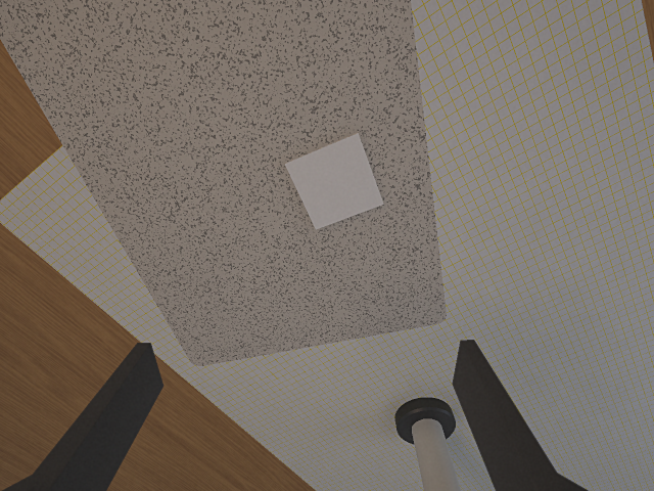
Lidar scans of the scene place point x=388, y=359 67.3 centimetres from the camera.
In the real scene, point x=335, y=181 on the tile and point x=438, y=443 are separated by 53.8 centimetres, point to point.
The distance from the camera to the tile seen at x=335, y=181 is 50.2 centimetres.
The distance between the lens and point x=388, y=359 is 67.3 centimetres.
